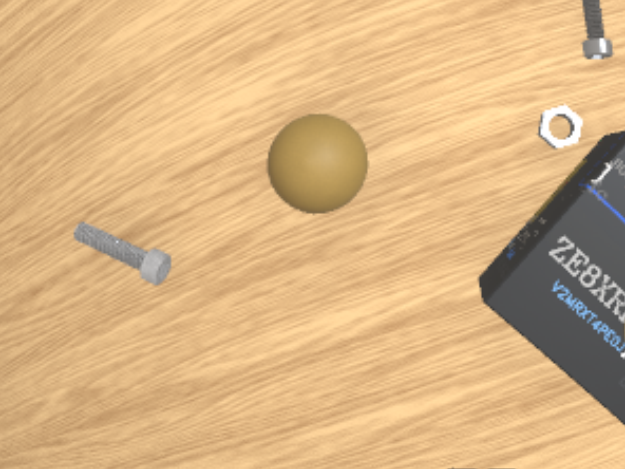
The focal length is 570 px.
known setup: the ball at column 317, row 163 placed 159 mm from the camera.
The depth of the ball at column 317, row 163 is 159 mm.
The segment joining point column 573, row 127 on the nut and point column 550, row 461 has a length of 119 mm.
